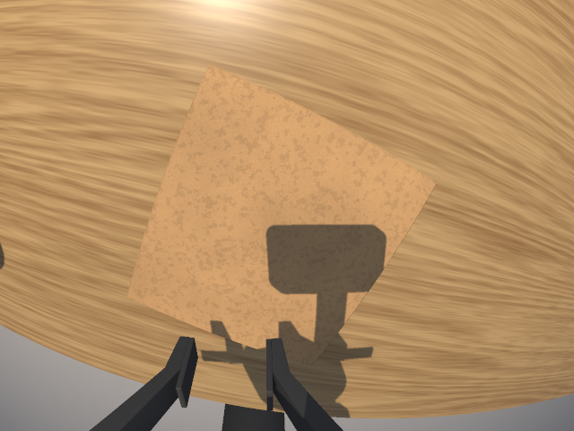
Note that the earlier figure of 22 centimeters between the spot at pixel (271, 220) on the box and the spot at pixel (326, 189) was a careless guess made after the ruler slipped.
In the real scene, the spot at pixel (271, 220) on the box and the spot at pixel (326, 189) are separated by 3 centimeters, point to point.
